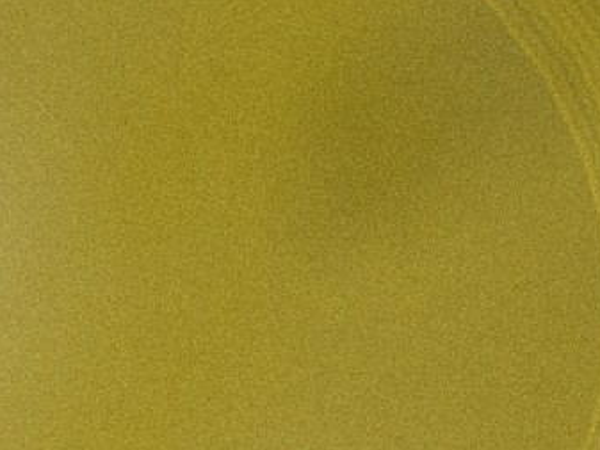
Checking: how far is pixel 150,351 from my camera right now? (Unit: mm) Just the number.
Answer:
164
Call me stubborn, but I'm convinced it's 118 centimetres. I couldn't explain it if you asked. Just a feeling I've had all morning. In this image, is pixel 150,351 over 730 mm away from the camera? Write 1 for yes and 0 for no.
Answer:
0
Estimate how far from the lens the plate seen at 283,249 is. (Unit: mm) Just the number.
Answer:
159
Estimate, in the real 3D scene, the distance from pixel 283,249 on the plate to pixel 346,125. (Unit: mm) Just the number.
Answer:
21
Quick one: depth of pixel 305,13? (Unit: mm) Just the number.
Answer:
149
